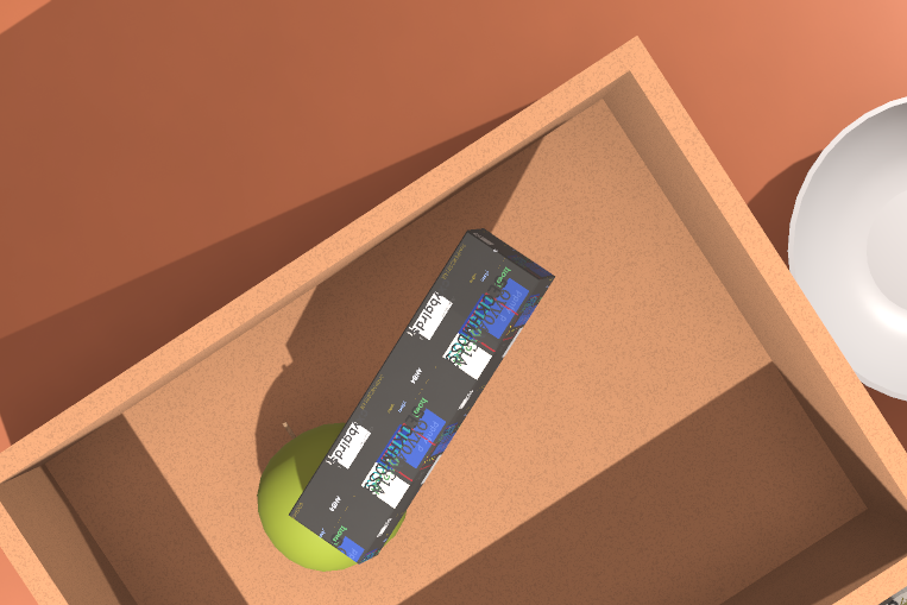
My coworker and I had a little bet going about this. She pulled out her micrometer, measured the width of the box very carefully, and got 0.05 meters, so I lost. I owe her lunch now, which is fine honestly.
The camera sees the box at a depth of 1.57 meters.
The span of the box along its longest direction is 0.18 meters.
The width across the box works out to 0.05 meters.
